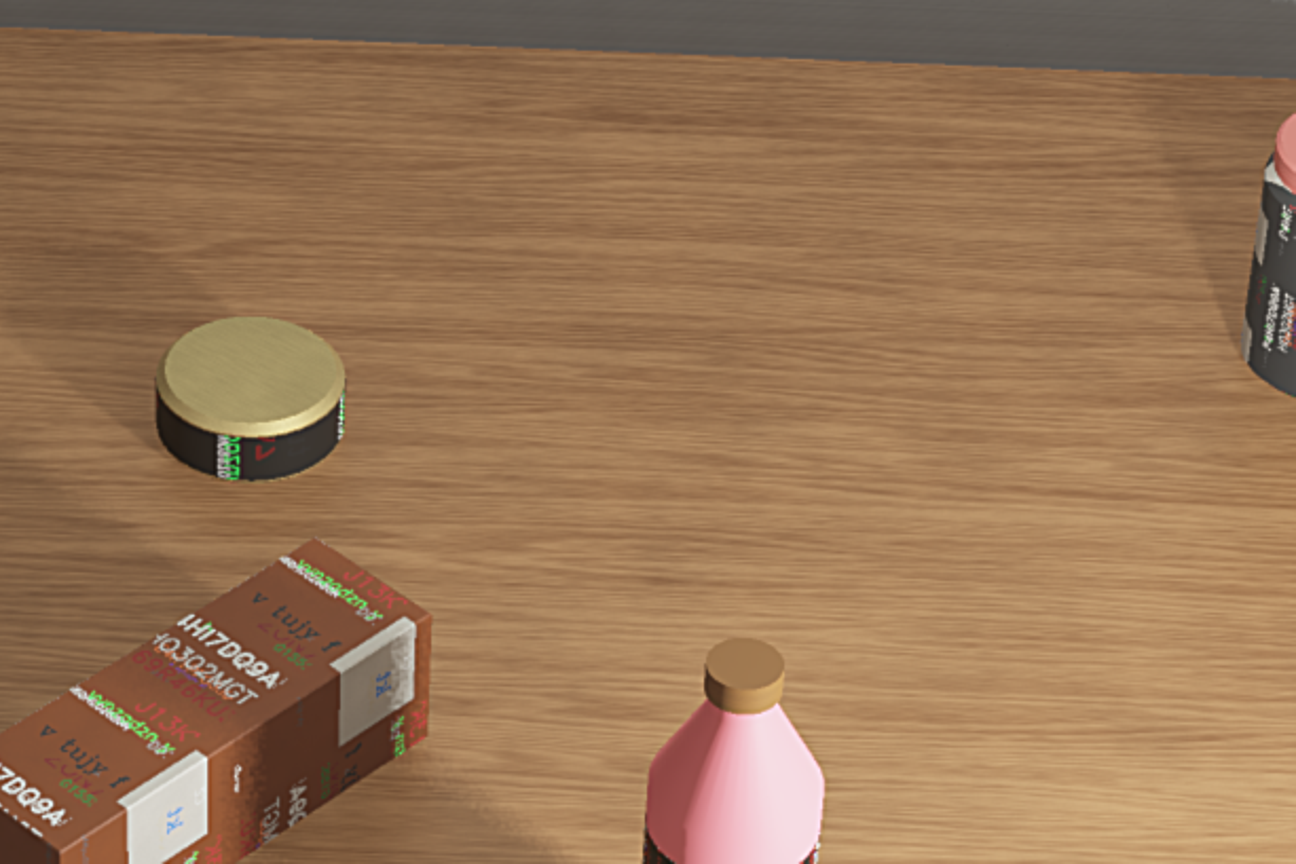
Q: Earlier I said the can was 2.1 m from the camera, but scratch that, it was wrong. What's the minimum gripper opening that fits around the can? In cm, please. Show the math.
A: Distance from the camera ~ 260.4 cm
Edge pixels: (157, 400), (343, 400)
Apparent size = 343 - 157 = 186 px
Focal length ~ 5830 px
True size = distance from the camera * apparent size / focal length = 260.4 * 186 / 5830 = 8.3 cm
